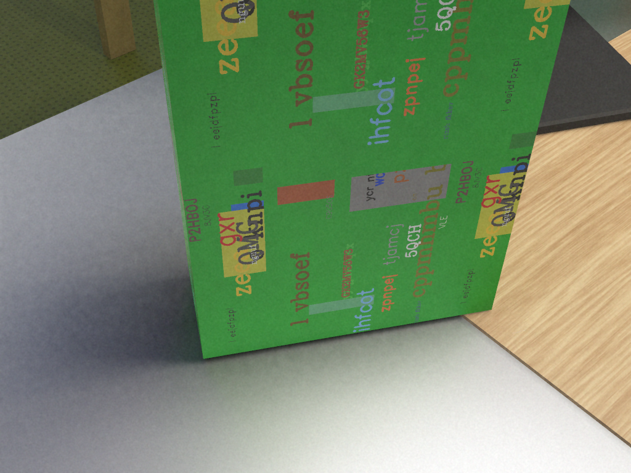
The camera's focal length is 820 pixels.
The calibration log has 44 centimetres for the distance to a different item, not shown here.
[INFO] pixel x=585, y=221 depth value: 49 centimetres
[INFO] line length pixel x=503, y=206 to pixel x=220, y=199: 13.5 centimetres
